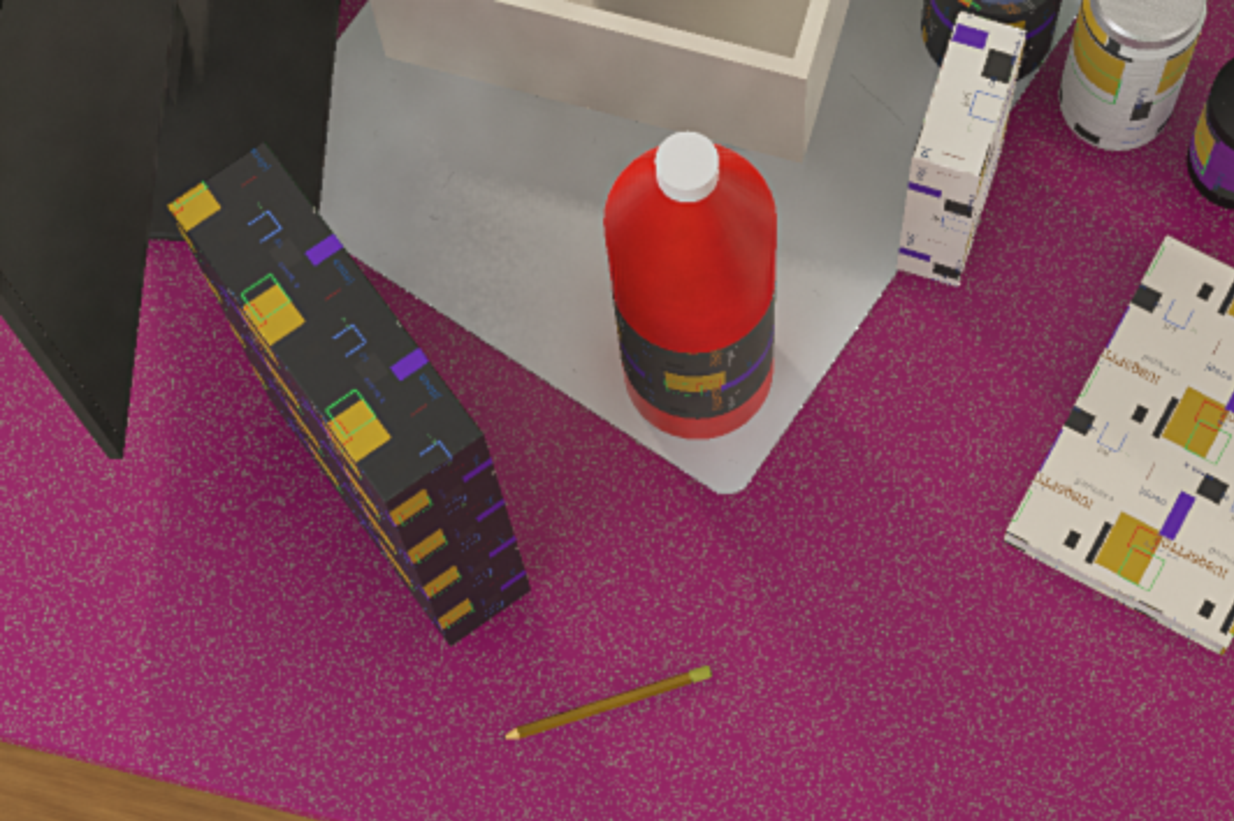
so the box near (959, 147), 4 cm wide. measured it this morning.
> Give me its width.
4 cm.
